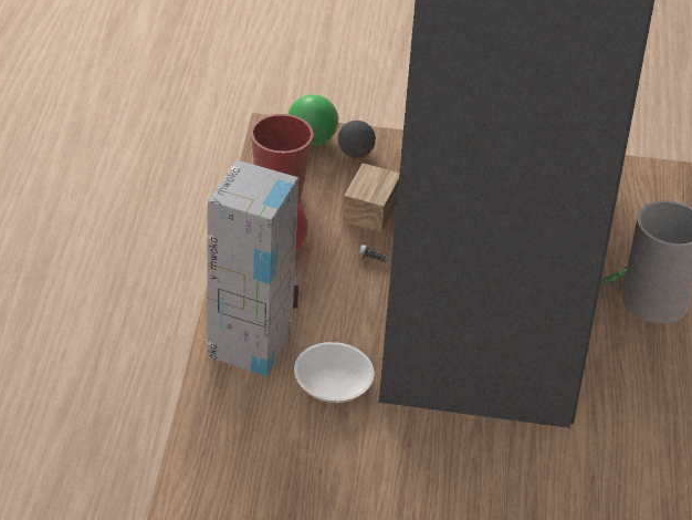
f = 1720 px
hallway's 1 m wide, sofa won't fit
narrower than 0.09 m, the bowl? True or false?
True.

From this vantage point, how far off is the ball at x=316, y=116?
It's about 1.94 m away.

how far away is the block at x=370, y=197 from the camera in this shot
Approximately 1.85 m.

